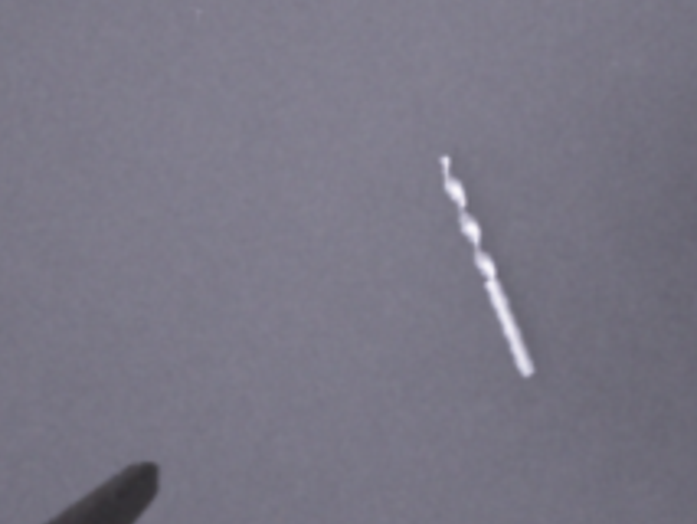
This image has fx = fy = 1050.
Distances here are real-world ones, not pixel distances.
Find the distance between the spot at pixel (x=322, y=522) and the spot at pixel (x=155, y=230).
11.1 centimetres

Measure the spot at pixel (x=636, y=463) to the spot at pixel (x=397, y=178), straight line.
12.4 centimetres

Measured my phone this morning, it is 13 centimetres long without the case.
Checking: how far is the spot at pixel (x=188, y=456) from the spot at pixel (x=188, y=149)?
10.2 centimetres

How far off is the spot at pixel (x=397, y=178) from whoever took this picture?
34.5 centimetres

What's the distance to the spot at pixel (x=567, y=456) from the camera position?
35.4 centimetres

